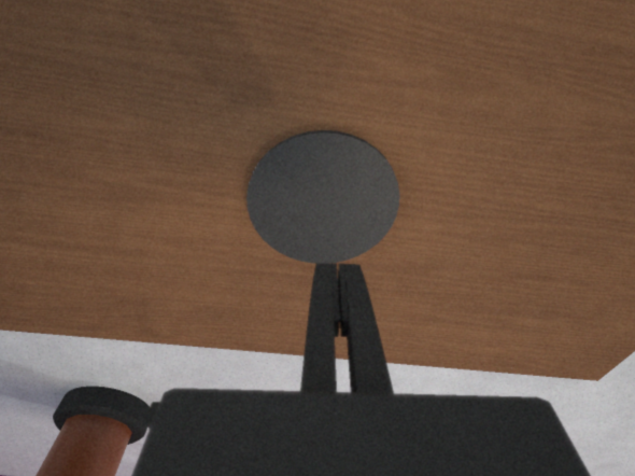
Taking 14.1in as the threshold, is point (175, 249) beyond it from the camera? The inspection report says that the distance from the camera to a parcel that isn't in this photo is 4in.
nope

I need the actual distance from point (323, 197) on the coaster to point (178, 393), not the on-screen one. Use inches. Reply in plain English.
That's roughly 5.5in.

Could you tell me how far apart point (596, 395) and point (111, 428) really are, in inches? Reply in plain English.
~19.2in

